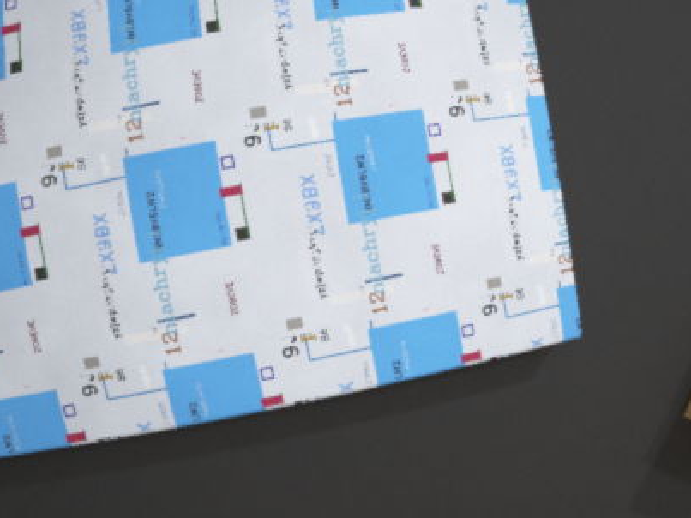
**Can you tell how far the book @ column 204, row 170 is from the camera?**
18.2 cm

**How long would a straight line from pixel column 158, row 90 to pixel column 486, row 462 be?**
16 cm

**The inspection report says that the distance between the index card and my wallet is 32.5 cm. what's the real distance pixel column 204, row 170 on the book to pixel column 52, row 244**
5 cm

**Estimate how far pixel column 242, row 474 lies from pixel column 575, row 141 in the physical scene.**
15.9 cm

